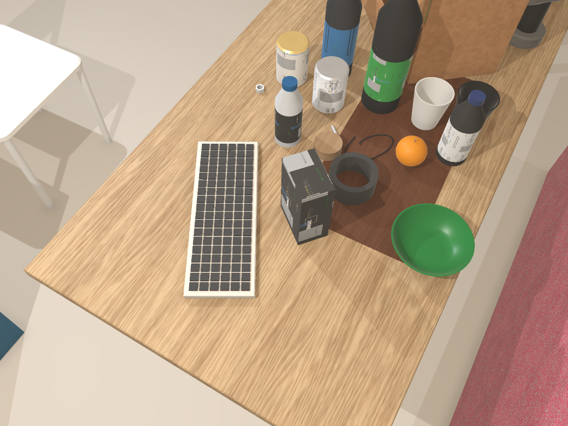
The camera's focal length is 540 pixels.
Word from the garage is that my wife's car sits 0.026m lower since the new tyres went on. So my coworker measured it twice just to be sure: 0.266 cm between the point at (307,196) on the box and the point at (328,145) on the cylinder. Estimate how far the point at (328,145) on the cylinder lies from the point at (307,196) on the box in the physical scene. Roughly 0.266m. The 0.266 cm figure must have the wrong number or unit.
